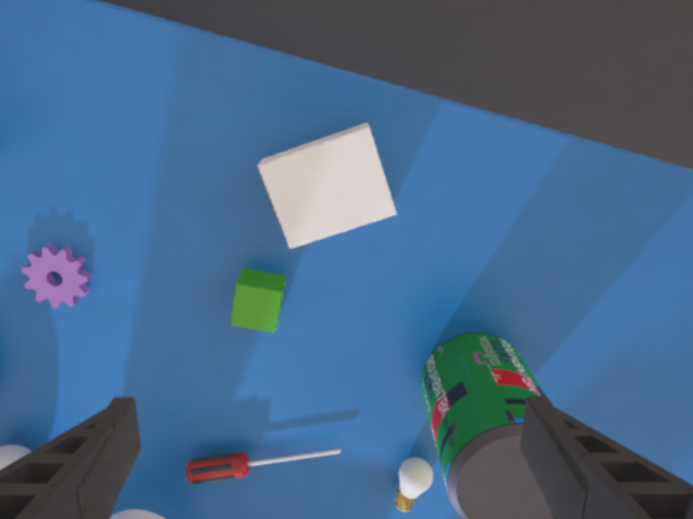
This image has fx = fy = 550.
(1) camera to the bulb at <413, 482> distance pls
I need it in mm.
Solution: About 401mm from the camera.
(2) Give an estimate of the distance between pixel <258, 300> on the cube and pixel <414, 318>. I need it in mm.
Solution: Close to 110mm.
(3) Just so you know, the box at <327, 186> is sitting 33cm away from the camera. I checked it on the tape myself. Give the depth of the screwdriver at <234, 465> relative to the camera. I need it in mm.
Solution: 408mm from the camera.
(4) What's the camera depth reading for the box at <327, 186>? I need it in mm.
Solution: Depth: 330mm.
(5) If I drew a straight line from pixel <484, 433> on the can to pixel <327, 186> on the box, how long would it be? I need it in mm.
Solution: It comes to 162mm.
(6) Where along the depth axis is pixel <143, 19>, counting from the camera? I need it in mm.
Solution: That's 321mm.
